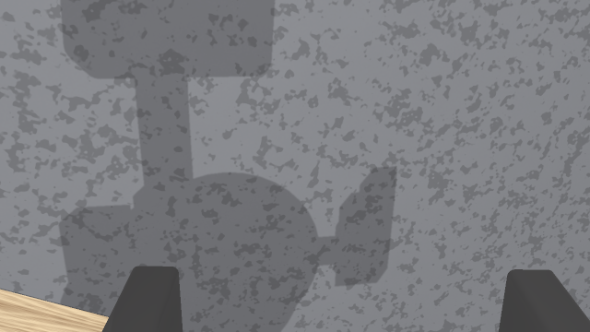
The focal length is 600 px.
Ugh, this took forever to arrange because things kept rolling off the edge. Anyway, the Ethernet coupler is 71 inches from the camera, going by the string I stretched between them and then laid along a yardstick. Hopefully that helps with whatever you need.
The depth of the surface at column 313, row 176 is 8.9 inches.
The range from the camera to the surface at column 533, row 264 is 10.8 inches.
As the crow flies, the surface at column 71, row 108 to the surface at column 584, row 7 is 7.4 inches.
